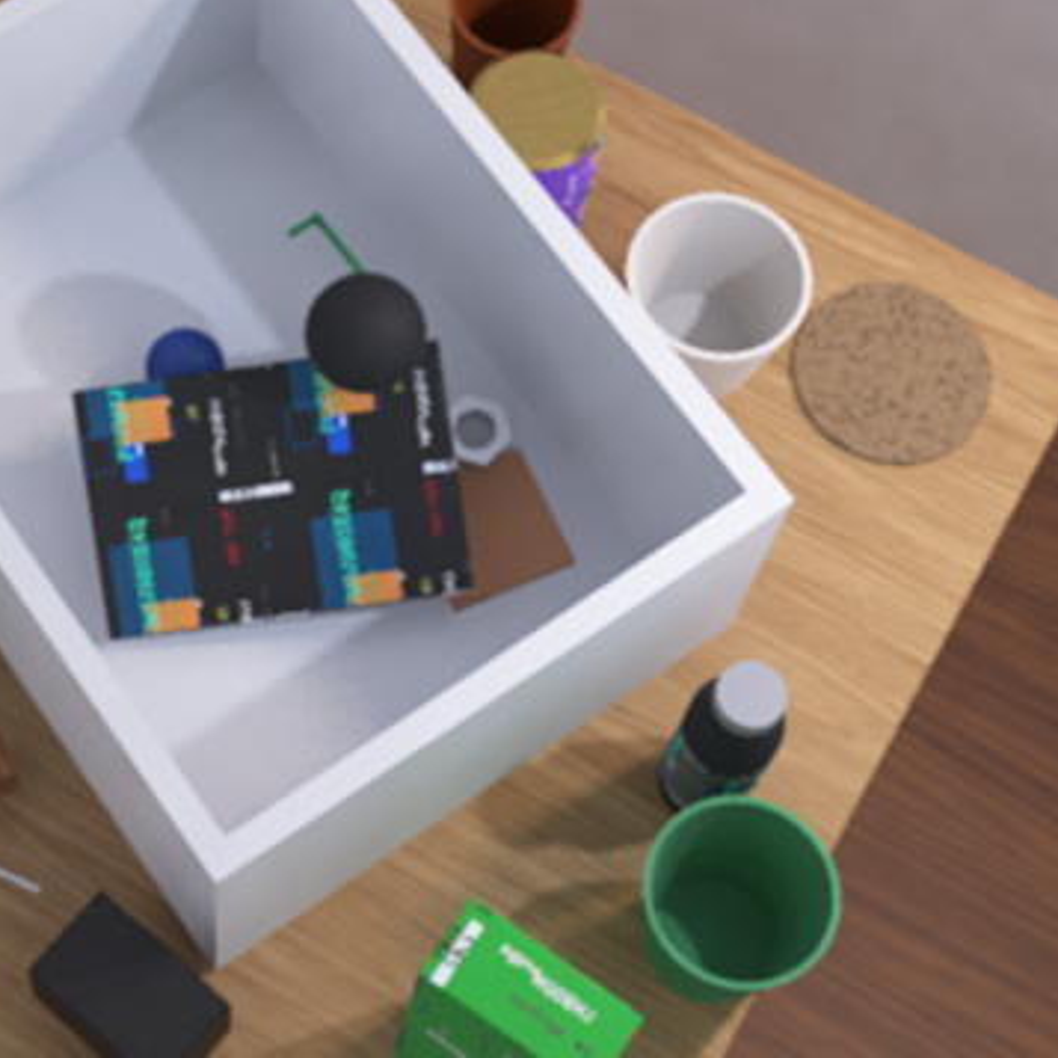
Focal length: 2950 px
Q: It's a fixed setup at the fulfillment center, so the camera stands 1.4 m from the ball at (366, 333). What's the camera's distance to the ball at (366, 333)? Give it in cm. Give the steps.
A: Distance from the camera = 140.0 cm, as given
Answer: 140.0 cm
